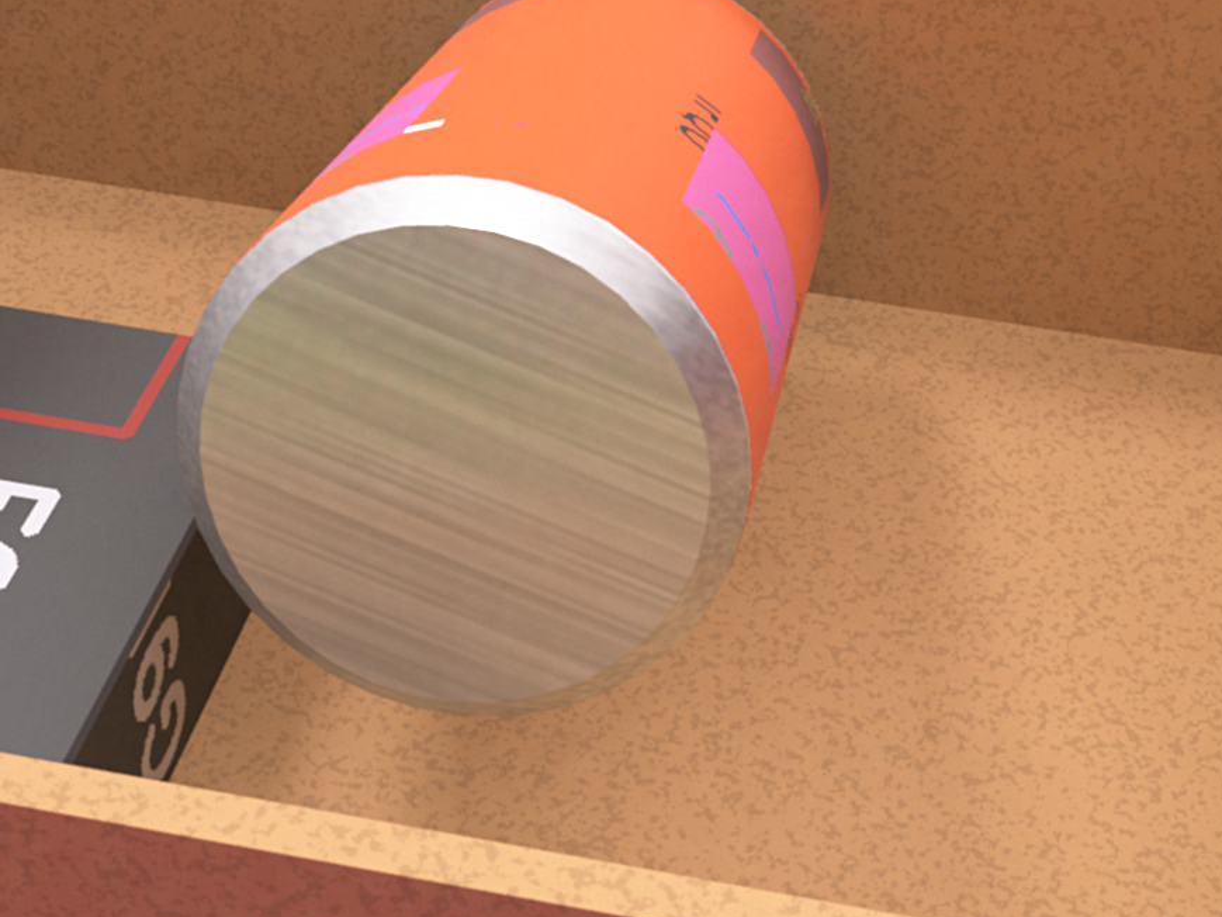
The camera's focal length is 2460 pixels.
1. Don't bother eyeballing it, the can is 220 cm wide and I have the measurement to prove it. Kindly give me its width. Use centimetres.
That 220 cm doesn't fit this picture. I'd estimate 6.5 cm.
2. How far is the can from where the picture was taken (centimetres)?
I'd say 26.8 cm.
